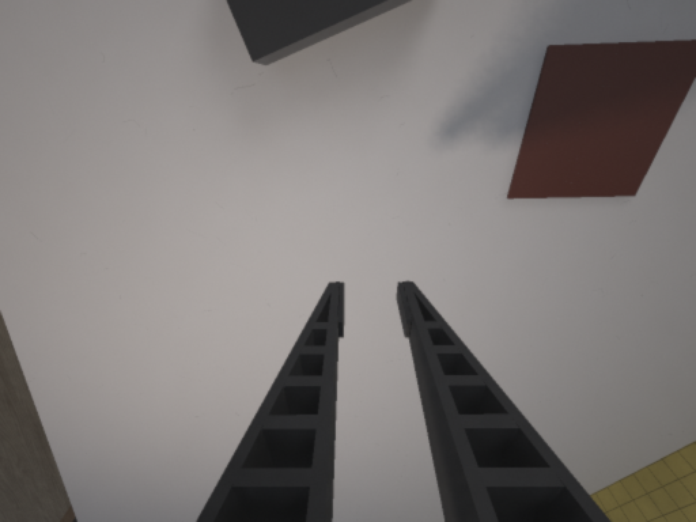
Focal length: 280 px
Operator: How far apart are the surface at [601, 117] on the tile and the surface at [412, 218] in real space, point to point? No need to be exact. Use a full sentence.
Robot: Measured point to point, the surface at [601, 117] on the tile and the surface at [412, 218] are 0.13 meters apart.
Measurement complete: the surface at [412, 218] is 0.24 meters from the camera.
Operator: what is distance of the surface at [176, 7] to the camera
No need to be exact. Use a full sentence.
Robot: The distance between the lens and the surface at [176, 7] is 0.17 meters.
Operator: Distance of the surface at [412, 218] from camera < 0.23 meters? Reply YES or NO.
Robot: NO.
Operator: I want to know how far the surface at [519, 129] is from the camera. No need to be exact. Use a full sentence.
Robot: The distance between the lens and the surface at [519, 129] is 0.2 meters.
